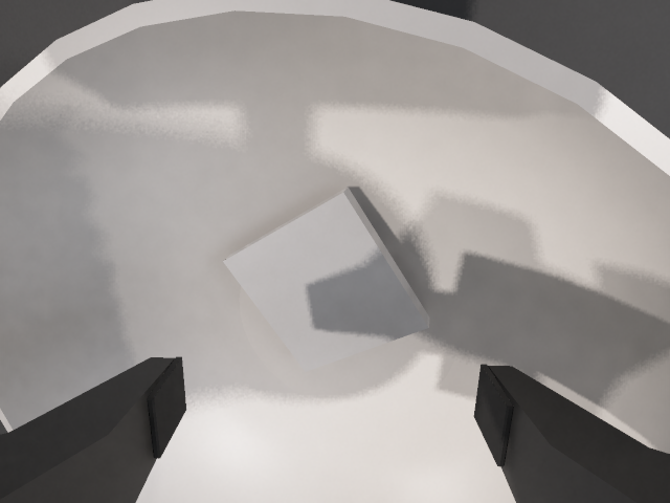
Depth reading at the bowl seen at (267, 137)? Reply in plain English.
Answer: The bowl seen at (267, 137) has a depth from the camera of 10.7 centimetres.
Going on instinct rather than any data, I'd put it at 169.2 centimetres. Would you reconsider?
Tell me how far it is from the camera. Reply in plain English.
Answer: The range from the camera to the bowl seen at (267, 137) is 10.7 centimetres.
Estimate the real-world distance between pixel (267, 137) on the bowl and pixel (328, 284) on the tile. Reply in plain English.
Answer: The direct distance between pixel (267, 137) on the bowl and pixel (328, 284) on the tile works out to 4.7 centimetres.
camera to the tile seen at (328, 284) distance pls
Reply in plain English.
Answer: In camera coordinates, the tile seen at (328, 284) has a depth of 12.8 centimetres.
